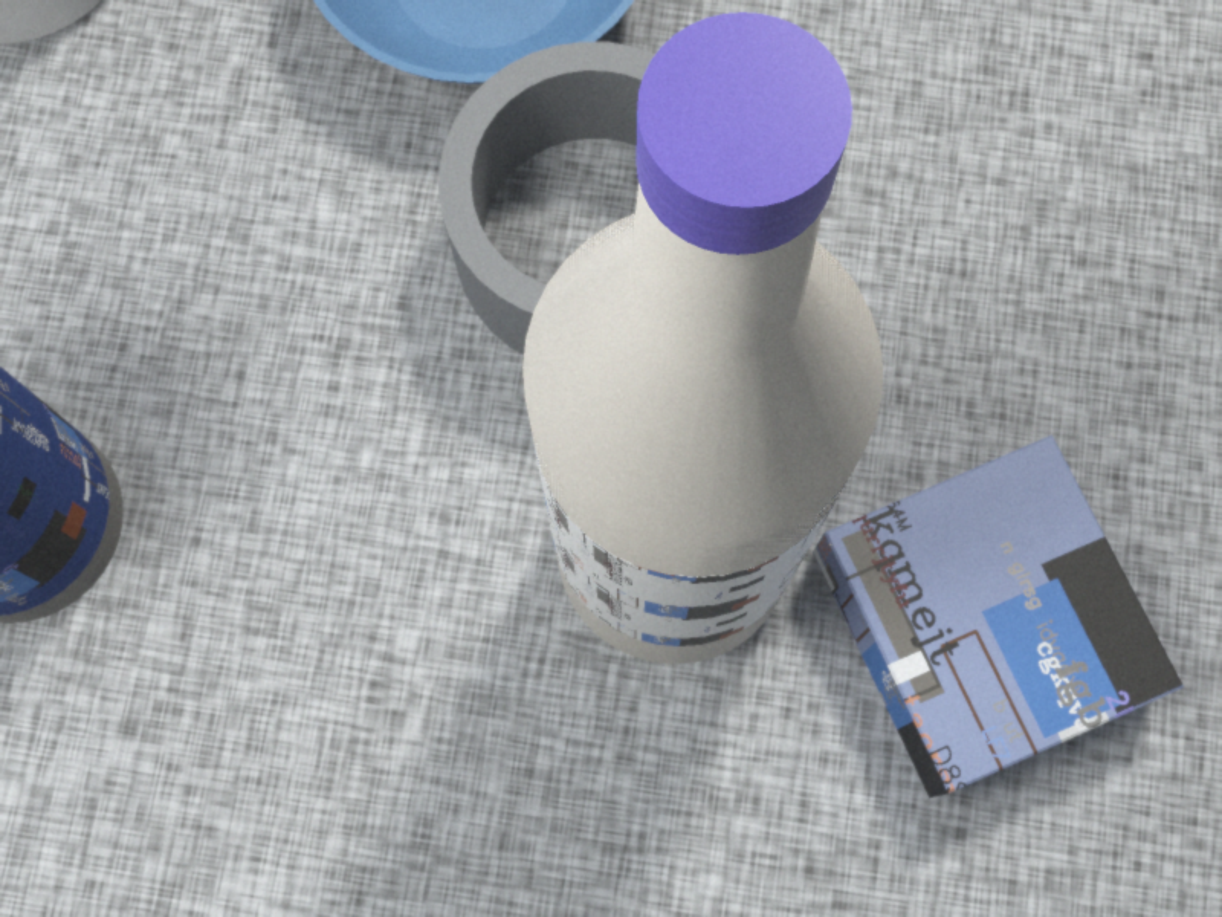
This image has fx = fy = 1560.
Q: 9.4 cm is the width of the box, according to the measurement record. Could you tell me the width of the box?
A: 9.4 cm
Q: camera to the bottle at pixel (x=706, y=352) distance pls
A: 31.2 cm
